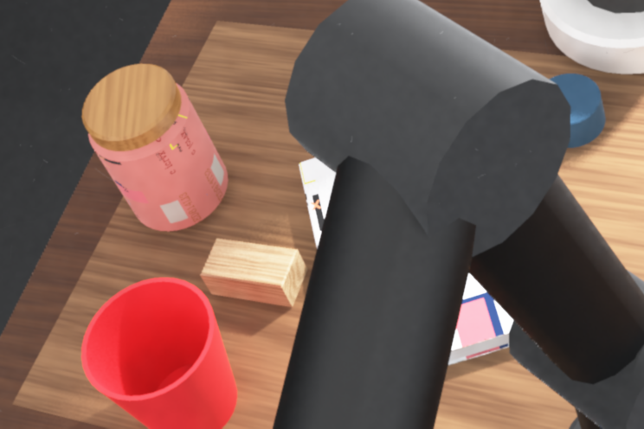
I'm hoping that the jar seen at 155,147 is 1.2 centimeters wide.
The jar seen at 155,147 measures 7 centimeters across.
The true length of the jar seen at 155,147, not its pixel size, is 12 centimeters.
